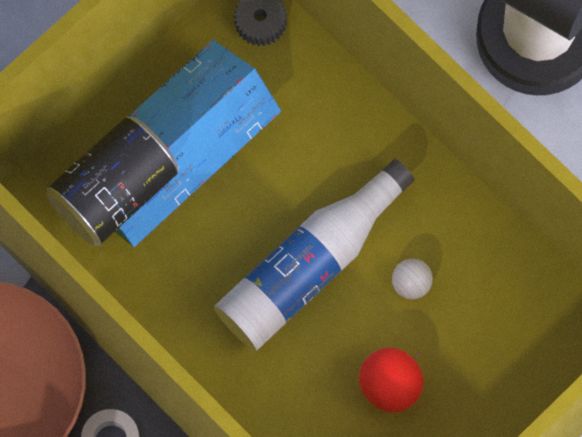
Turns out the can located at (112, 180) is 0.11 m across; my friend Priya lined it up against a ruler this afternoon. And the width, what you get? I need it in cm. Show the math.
True size = 11.0 cm (your figure)
No estimate is needed, so the answer is 11.0 cm.
